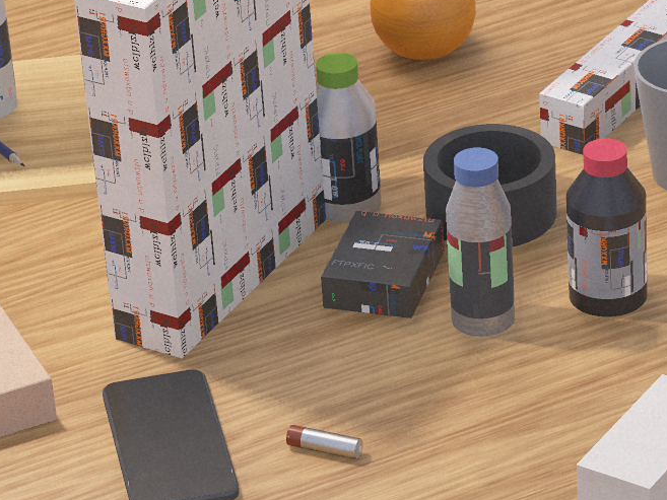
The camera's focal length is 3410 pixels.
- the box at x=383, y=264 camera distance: 2.4 m
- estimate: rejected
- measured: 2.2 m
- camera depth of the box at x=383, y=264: 2.2 m
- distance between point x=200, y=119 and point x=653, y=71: 0.4 m
